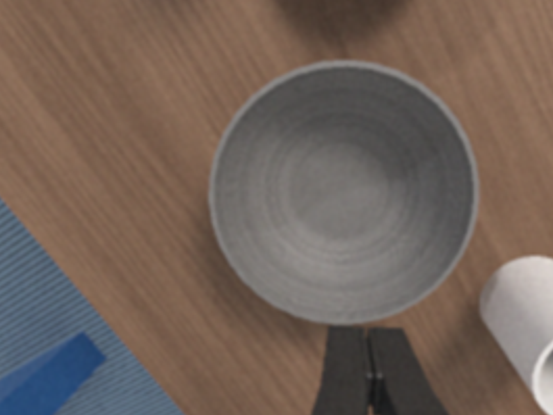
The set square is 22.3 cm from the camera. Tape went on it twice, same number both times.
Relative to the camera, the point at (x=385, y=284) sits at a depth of 25.9 cm.
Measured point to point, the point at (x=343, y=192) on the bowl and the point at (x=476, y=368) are 18.8 cm apart.
